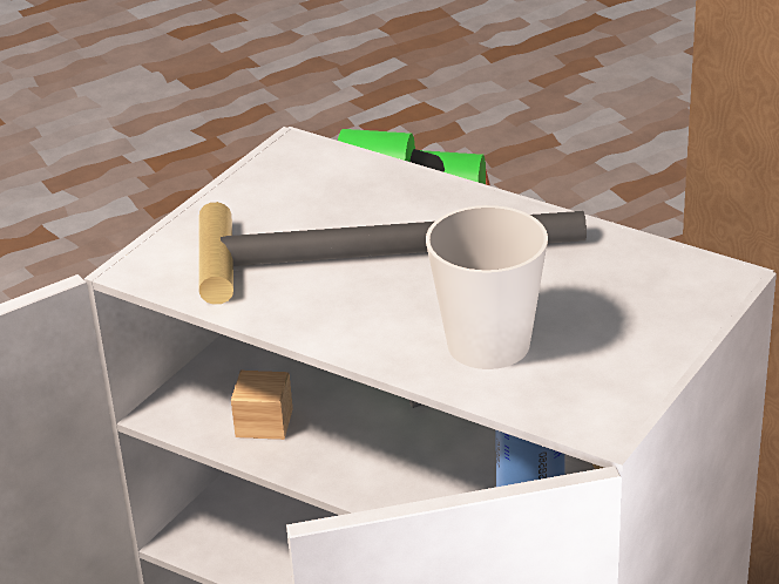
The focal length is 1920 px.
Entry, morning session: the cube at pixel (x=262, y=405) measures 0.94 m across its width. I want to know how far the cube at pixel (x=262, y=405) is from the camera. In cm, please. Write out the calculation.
0.94 m can't be right, so I'll go by the picture.
Physical span ≈ 4.9 cm
Endpoints: (231, 403), (291, 406)
Apparent span = √((291 − 231)² + (406 − 403)²) = 60 px
Distance from the camera = focal length × physical span / apparent span = 1920 × 4.9 / 60 = 156.8 cm
